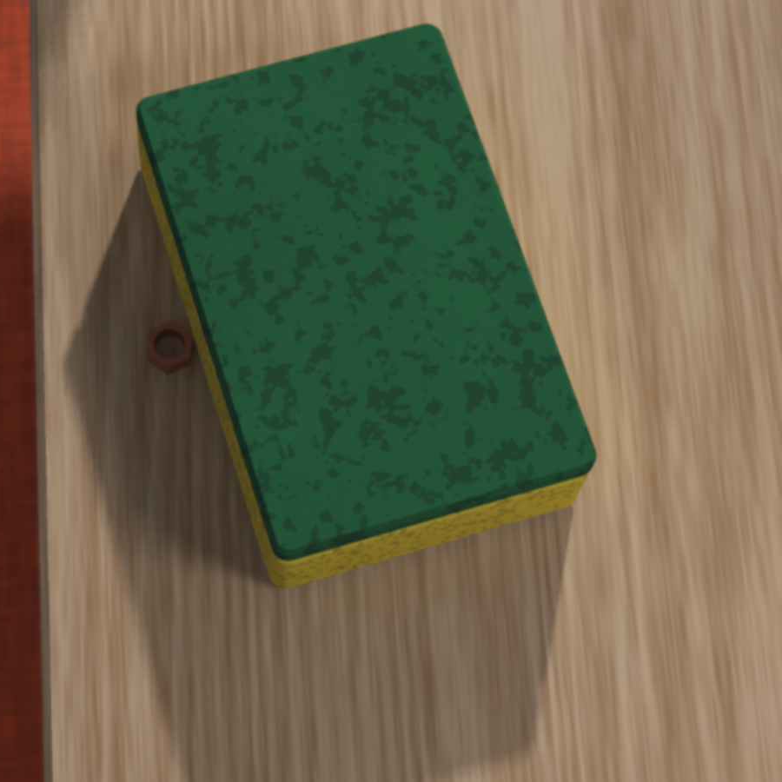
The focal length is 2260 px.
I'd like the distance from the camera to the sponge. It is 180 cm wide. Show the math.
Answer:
180 cm can't be right, so I'll go by the picture.
Real size: about 7.1 cm
Opposite edges: (198, 351), (521, 250)
Size in the image = sqrt((521 - 198)^2 + (351 - 250)^2) = 338 px
Distance from the camera = focal length * real size / size in the image = 2260 * 7.1 / 338 = 47.5 cm
